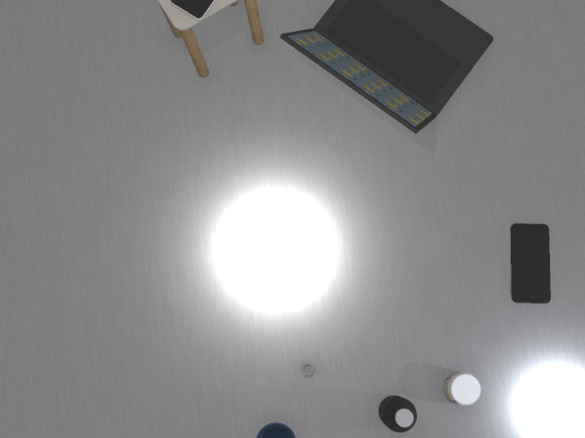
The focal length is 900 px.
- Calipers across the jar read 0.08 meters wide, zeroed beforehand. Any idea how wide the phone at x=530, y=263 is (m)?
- 0.09 meters wide.
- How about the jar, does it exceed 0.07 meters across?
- Yes.
